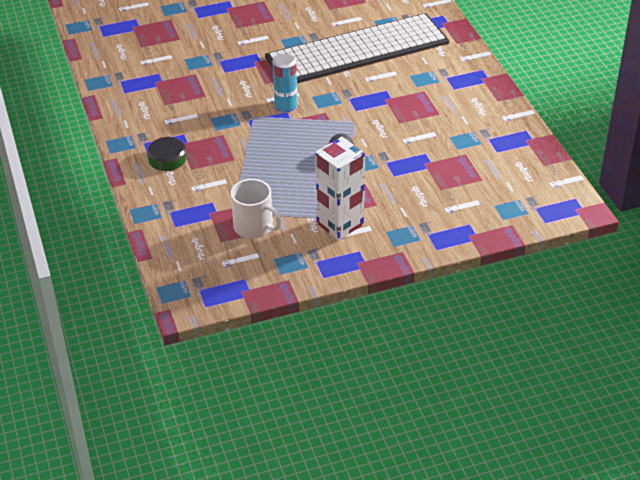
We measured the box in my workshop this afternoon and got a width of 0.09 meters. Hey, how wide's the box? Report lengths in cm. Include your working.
Physical size ≈ 9.0 cm (from the question)
No estimate is needed, so the answer is 9.0 cm.
